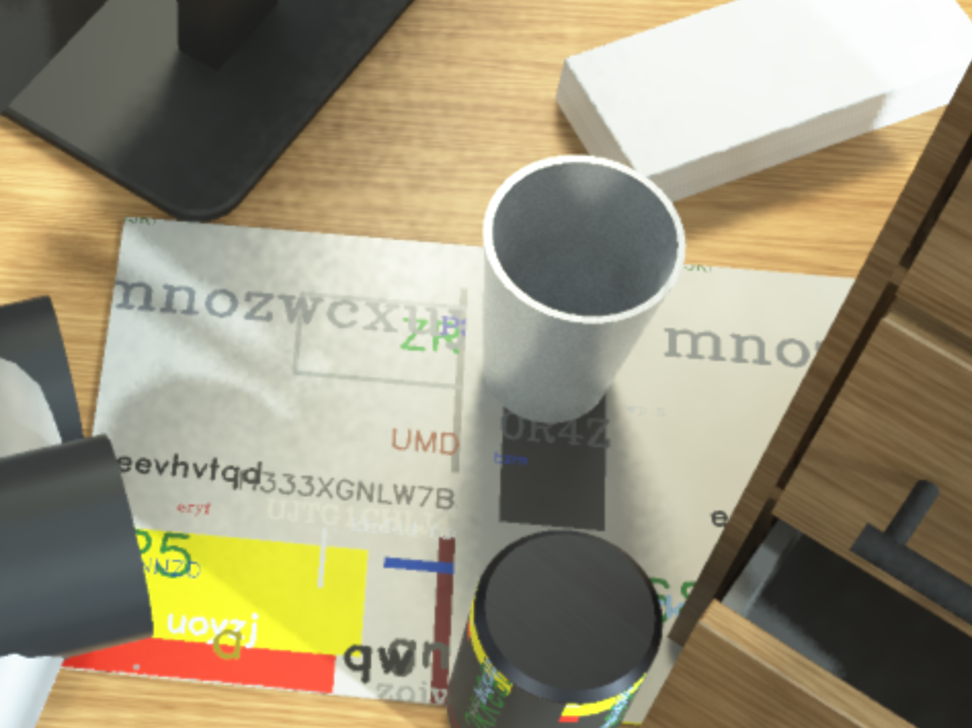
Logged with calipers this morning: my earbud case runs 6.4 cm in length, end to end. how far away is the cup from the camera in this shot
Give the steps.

True size ≈ 12.2 cm
Opposite edges: (581, 415), (585, 157)
Size in pixels = √((585 - 581)² + (415 - 157)²) = 258 px
Focal length ≈ 1980 px
Depth = focal length × true size / size in pixels = 1980 × 12.2 / 258 = 93.6 cm
